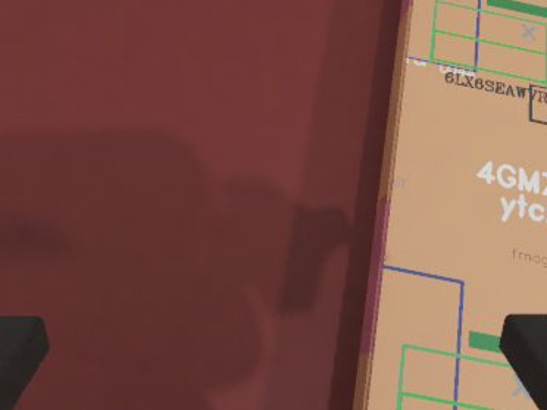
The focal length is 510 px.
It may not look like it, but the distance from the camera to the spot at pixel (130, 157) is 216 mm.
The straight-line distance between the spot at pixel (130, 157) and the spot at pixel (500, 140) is 157 mm.
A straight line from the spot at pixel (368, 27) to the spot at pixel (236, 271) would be 136 mm long.
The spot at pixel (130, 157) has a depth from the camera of 216 mm.
